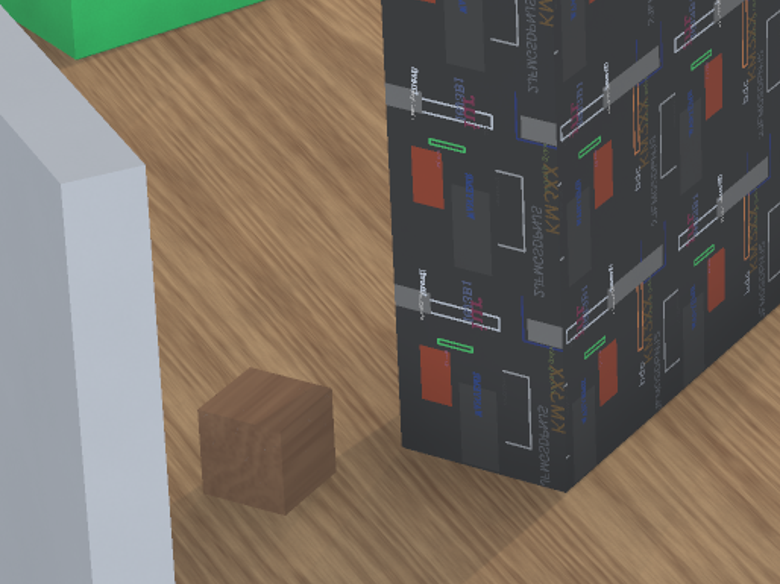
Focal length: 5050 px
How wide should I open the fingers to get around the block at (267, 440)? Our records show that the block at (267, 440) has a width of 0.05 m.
0.05 m
